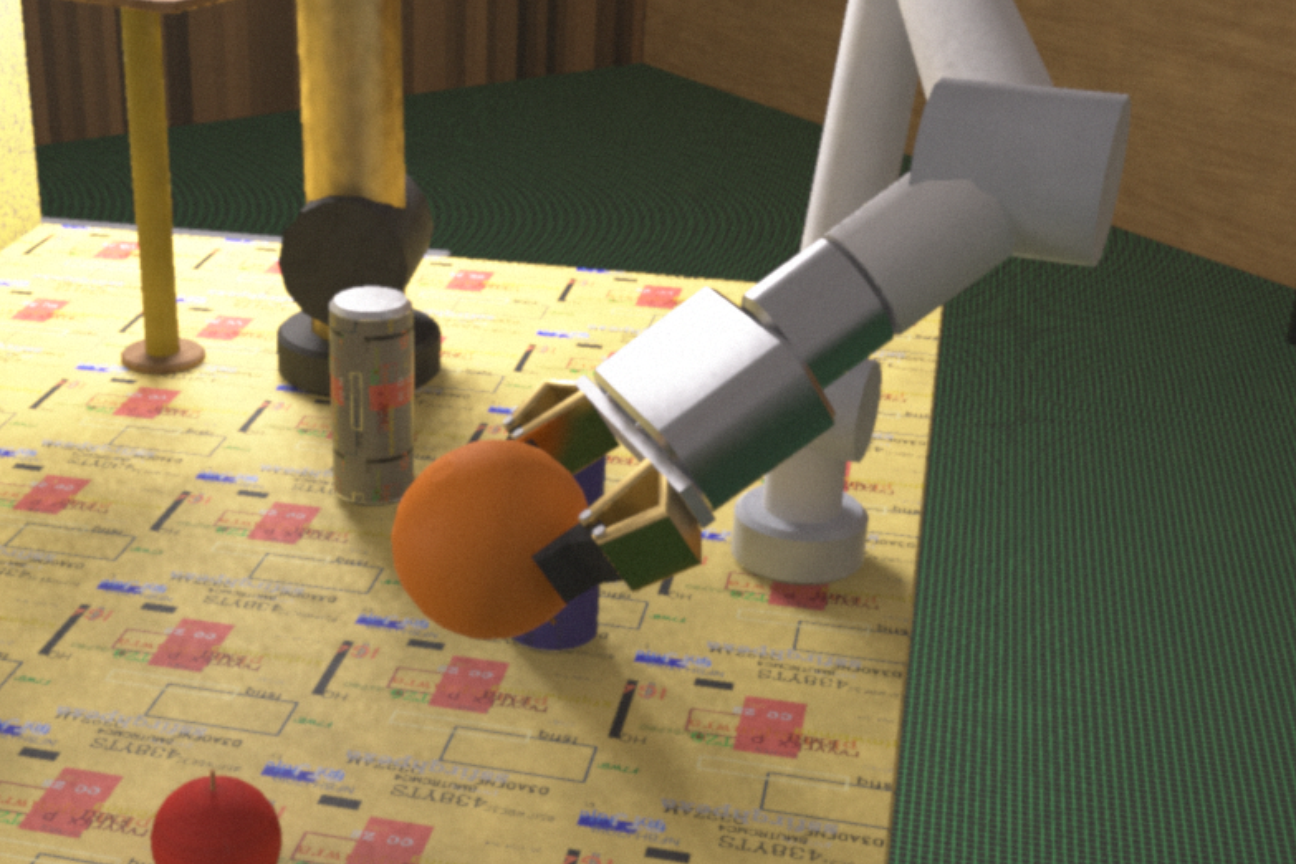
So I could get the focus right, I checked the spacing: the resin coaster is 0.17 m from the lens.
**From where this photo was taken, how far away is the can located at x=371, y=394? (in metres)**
1.2

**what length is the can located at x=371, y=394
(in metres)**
0.14

